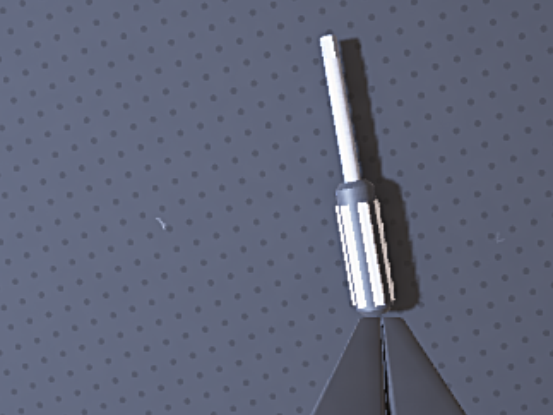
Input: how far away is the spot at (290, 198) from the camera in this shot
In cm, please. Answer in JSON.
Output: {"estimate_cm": 30.5}
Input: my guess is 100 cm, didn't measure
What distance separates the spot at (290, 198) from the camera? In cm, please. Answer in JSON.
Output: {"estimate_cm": 30.5}
